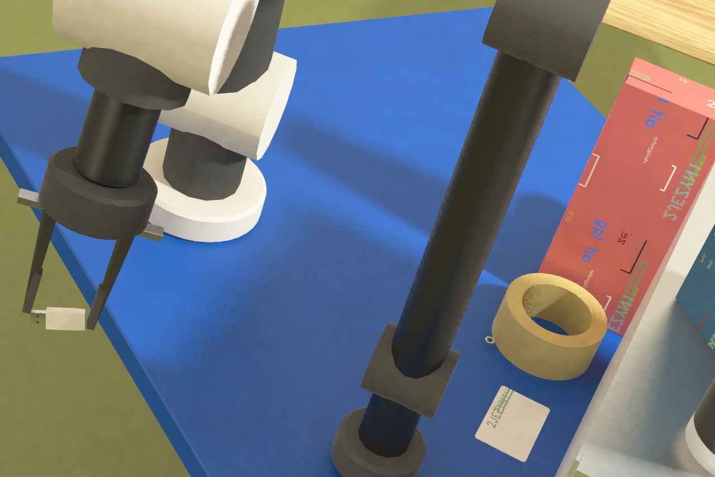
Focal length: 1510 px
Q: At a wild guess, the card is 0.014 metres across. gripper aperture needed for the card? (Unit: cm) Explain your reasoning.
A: Depth ≈ 147.7 cm
Edges: (487, 411), (537, 436)
Size in pixels = sqrt((537 - 487)^2 + (436 - 411)^2) = 56 px
Physical size = depth * size in pixels / focal length = 147.7 * 56 / 1510 = 5.5 cm
